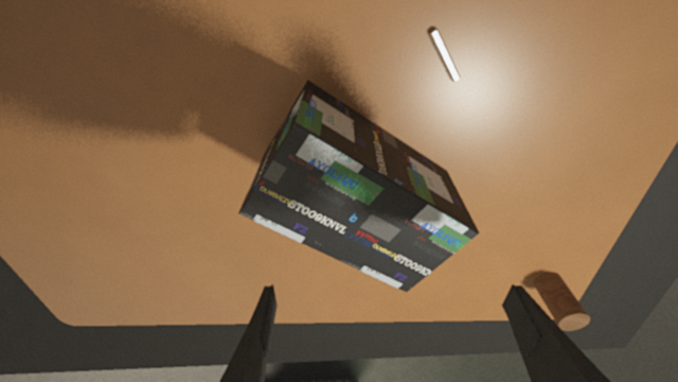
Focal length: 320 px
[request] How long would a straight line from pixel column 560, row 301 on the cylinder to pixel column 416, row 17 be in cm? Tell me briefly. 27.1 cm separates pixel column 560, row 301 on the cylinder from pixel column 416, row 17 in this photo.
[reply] 27.1 centimetres
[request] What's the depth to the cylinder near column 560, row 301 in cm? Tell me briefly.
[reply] It's 28.5 centimetres away.
